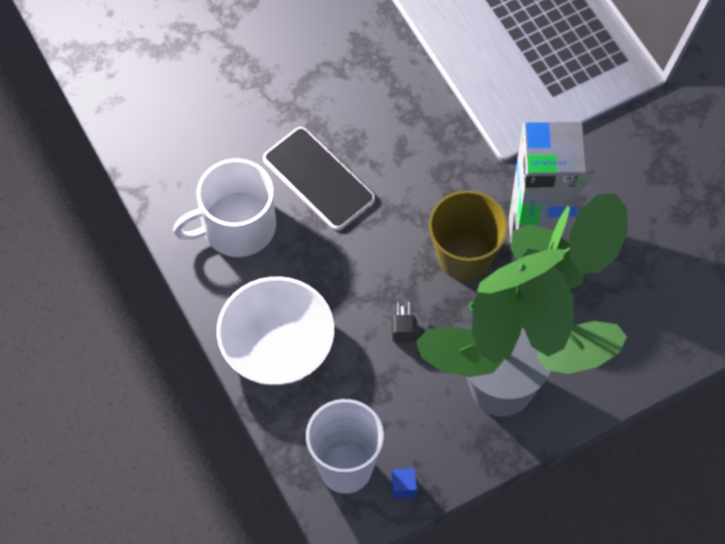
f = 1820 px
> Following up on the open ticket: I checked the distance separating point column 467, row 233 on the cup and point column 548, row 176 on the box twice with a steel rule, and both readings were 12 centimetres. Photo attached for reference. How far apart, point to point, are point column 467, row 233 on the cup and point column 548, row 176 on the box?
12 centimetres
